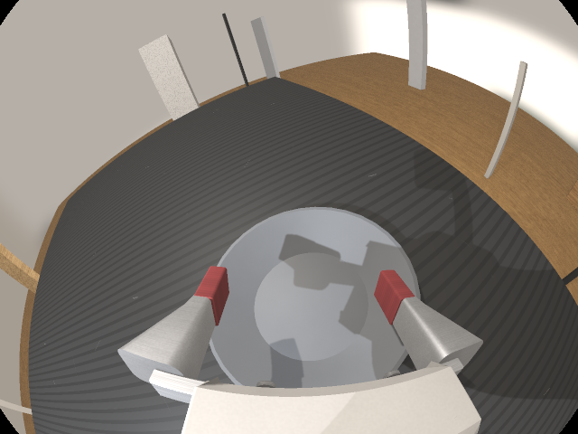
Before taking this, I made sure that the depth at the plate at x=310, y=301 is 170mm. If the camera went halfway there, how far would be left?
85mm.

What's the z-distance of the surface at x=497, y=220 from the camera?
Around 168mm.

